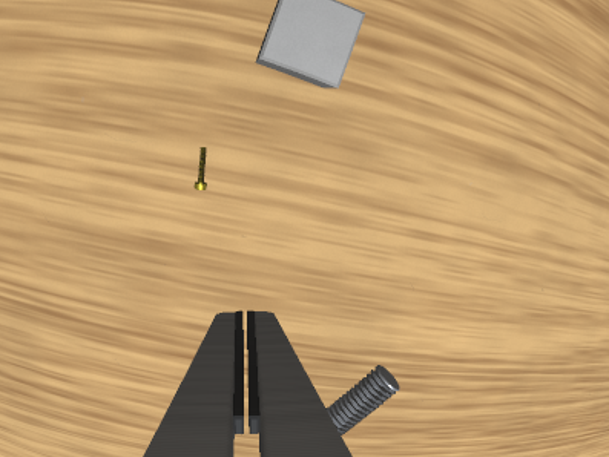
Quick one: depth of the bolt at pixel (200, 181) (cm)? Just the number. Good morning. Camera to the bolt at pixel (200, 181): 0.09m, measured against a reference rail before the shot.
9
